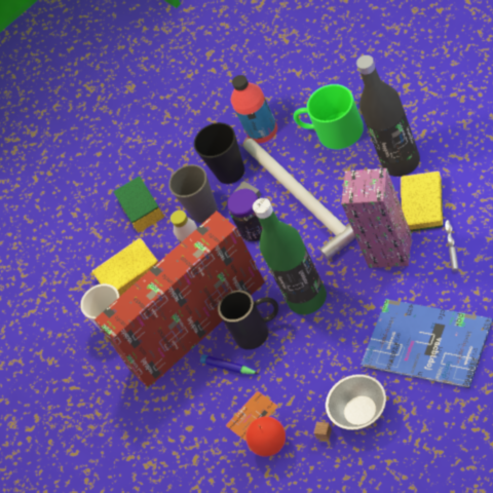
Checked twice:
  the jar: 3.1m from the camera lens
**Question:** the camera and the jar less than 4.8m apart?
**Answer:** yes

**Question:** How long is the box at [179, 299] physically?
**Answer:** 0.3m

